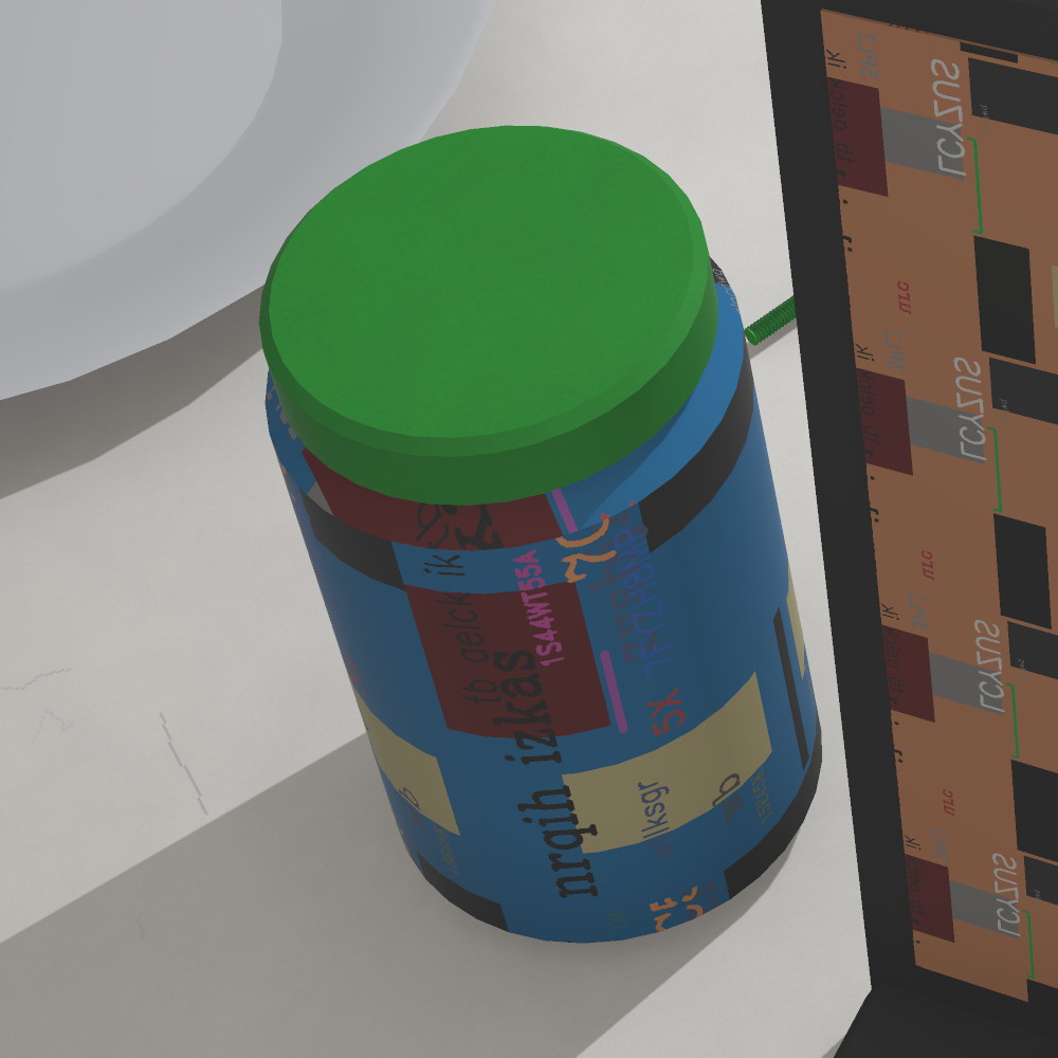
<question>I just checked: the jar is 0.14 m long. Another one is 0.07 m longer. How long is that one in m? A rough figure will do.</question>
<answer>0.21 m</answer>
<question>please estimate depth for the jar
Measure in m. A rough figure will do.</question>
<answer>about 0.62 m</answer>
